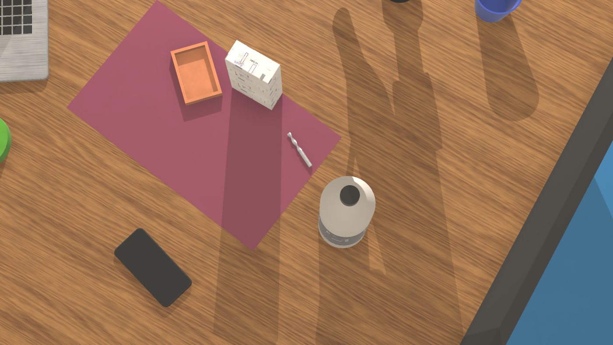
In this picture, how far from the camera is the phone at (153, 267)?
180 cm, roughly.
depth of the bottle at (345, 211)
Roughly 154 cm from the viewpoint.
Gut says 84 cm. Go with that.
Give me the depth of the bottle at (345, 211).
It's roughly 154 cm from the lens.
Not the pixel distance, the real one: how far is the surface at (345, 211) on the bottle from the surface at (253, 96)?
approx 38 cm
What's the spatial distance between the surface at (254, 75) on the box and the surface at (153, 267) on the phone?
About 40 cm.
